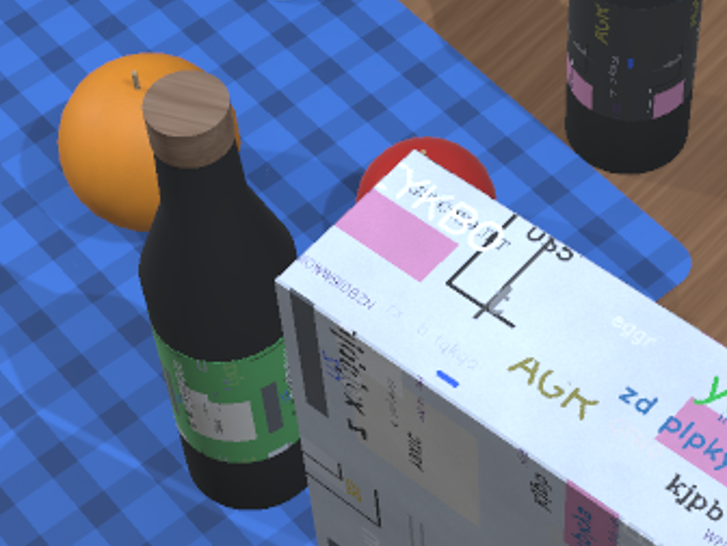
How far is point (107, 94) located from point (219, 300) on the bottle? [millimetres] about 194 mm
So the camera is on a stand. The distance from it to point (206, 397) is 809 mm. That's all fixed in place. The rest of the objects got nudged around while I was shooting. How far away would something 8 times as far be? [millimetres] 6472 mm
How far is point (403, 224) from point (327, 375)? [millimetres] about 49 mm
